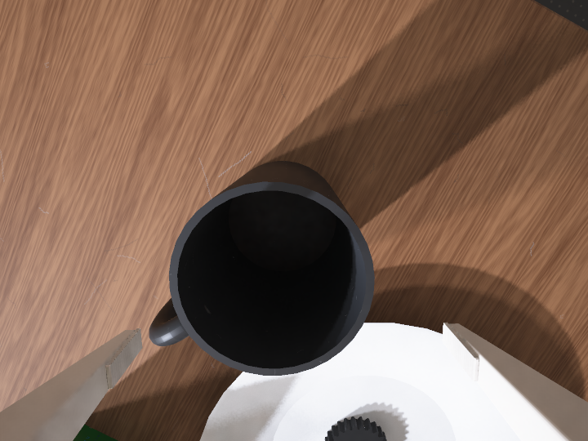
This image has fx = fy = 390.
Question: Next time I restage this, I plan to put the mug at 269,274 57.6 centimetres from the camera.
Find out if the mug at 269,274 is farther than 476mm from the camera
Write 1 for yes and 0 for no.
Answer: 0

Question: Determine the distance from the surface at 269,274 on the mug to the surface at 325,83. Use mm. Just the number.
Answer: 121

